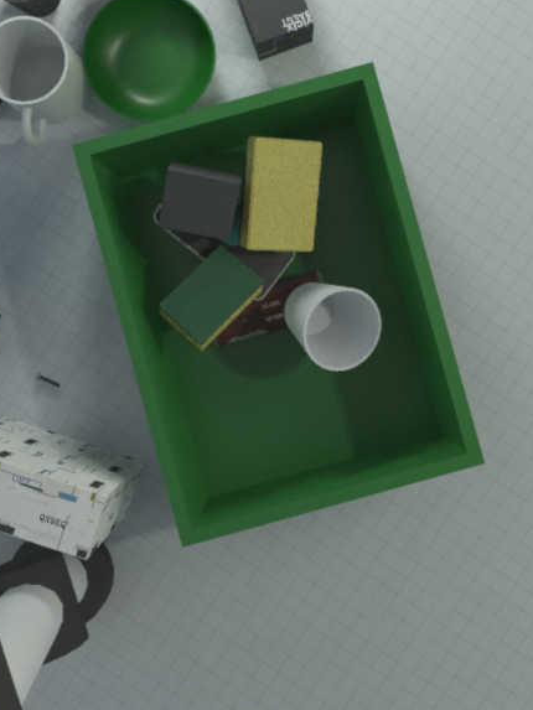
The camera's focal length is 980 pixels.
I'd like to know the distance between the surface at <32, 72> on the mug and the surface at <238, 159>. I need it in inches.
About 9.9 in
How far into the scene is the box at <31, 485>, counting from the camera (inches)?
About 35.7 in
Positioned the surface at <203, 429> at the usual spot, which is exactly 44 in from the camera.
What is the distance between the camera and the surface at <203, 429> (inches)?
44 in
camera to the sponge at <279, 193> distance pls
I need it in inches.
About 38.1 in
